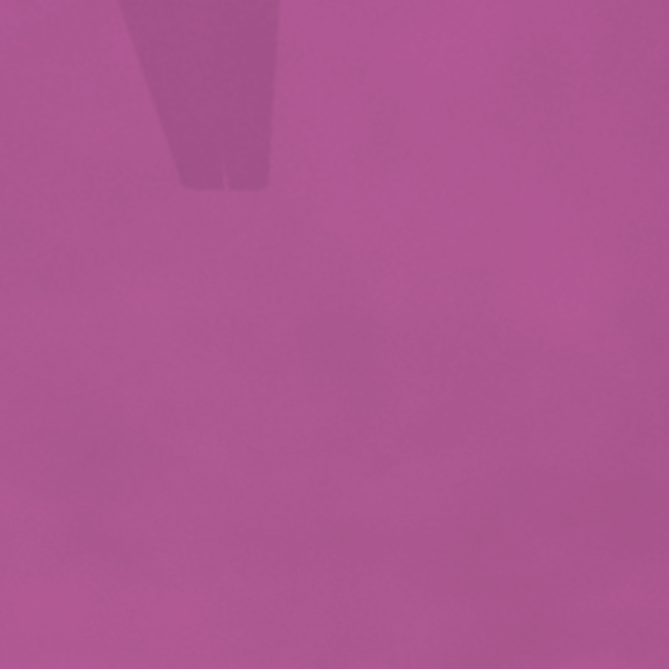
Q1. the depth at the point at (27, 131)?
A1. About 15.7 centimetres.

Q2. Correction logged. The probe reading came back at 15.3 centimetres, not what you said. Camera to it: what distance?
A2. I'll go with the given 15.3 centimetres.

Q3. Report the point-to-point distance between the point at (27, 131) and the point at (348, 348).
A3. 5.8 centimetres

